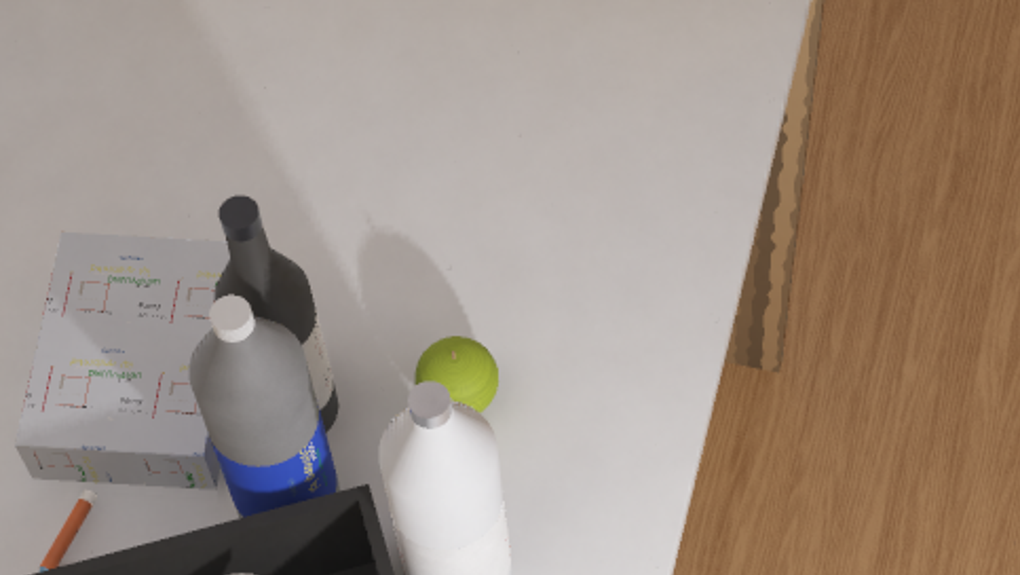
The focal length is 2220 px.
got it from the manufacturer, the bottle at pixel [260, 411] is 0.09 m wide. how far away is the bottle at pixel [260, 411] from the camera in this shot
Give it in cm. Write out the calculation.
Real size ≈ 9.0 cm (your figure)
Opposite edges: (203, 415), (311, 386)
Size in pixels = √((311 - 203)² + (415 - 386)²) = 112 px
Distance = focal length · real size / size in pixels = 2220 · 9.0 / 112 = 178.4 cm
